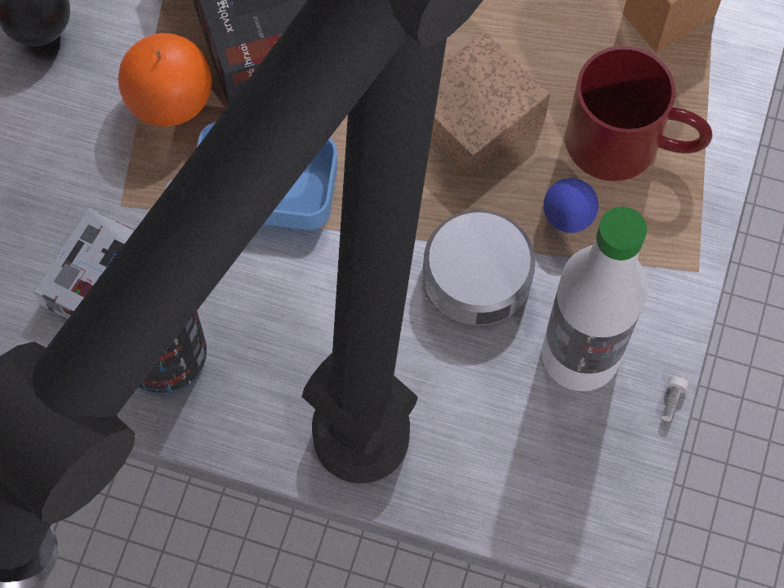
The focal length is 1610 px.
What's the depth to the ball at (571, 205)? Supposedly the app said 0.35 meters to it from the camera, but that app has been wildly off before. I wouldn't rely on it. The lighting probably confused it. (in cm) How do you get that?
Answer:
Physical span ≈ 4.2 cm
Opposite edges: (543, 205), (598, 205)
Span in pixels = 598 - 543 = 55 px
Depth = focal length · physical span / span in pixels = 1610 · 4.2 / 55 = 122.9 cm
